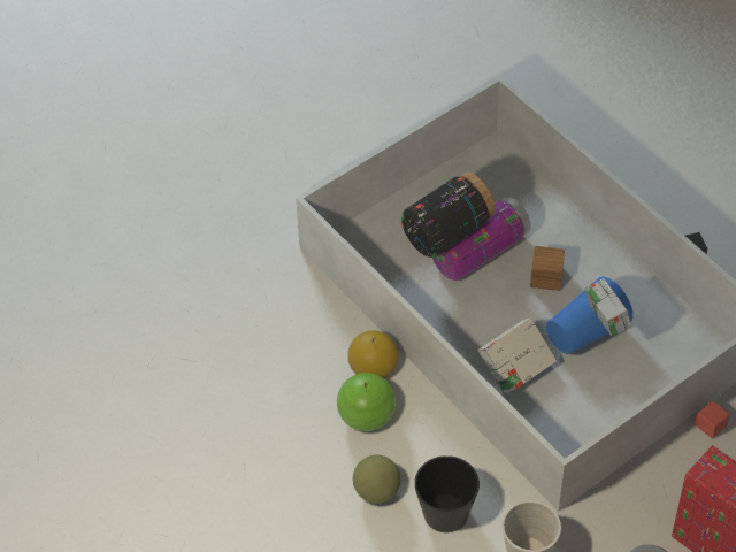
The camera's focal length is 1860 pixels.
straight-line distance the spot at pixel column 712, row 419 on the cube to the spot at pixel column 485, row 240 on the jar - 43 cm
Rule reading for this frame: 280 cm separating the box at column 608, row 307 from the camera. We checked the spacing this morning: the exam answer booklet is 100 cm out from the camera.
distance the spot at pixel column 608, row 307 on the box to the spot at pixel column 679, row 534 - 36 cm
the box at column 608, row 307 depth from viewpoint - 280 cm
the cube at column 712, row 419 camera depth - 279 cm
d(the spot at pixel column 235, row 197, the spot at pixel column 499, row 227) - 46 cm
